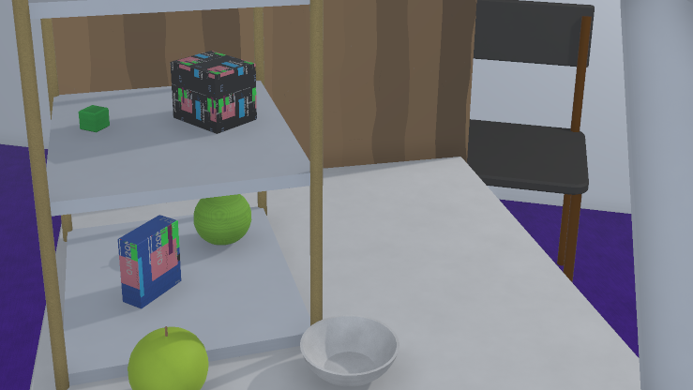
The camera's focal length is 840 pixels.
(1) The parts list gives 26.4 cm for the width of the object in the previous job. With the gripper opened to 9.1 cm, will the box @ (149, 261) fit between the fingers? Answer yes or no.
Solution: yes
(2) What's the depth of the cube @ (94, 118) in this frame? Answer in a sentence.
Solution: The z-distance from the camera to the cube @ (94, 118) is 96.7 cm.
